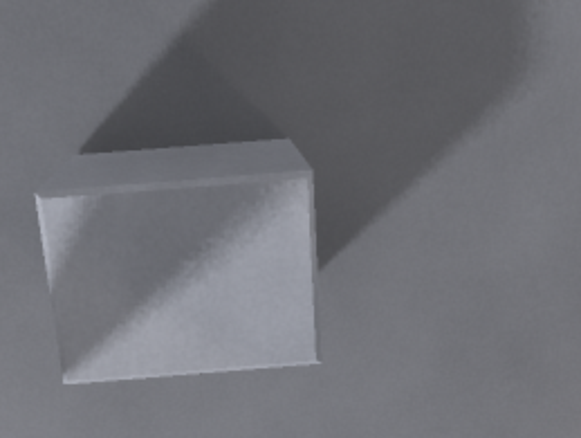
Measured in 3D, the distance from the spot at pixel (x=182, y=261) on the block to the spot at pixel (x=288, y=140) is 4 cm.
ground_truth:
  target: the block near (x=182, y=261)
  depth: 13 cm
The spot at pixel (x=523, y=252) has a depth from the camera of 18 cm.
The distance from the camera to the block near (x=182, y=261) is 13 cm.
